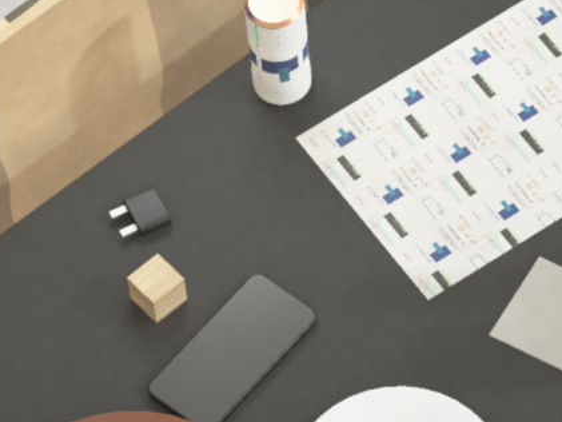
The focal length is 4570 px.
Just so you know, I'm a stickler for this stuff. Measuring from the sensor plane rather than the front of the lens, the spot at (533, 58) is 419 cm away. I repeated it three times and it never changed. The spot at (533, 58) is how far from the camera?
419 cm
